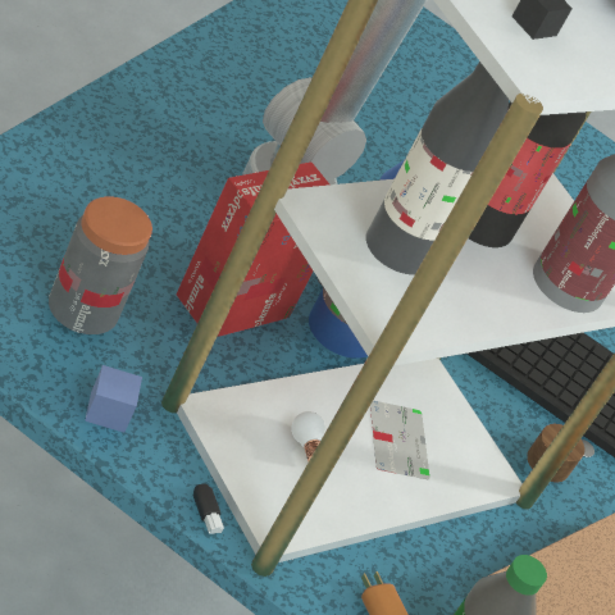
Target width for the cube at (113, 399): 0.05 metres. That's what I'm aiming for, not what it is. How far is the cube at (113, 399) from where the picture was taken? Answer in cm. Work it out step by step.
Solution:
Physical size ≈ 4.0 cm
Edge pixels: (91, 392), (136, 405)
Apparent size = √((136 − 91)² + (405 − 392)²) = 47 px
Focal length ≈ 1750 px
Depth = focal length × physical size / apparent size = 1750 × 4.0 / 47 = 148.9 cm
